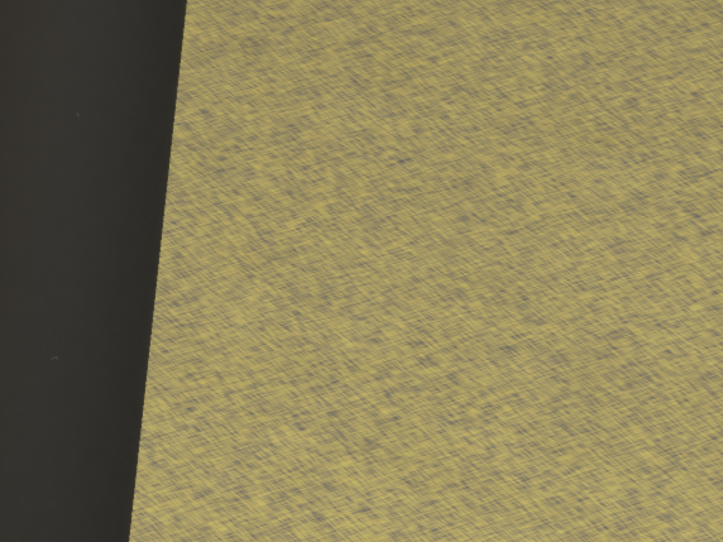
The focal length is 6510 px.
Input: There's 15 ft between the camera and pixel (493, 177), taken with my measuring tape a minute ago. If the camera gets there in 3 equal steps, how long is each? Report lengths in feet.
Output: 5 ft
